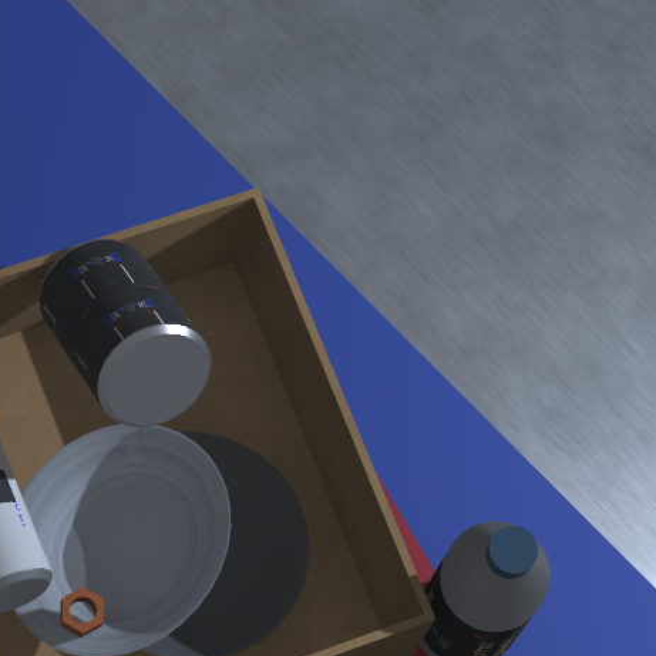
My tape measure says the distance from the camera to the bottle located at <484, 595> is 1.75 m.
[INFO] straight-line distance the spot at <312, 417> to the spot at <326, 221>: 0.77 m
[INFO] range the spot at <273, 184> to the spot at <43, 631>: 0.88 m
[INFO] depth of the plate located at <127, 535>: 1.81 m
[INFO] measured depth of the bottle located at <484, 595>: 1.75 m
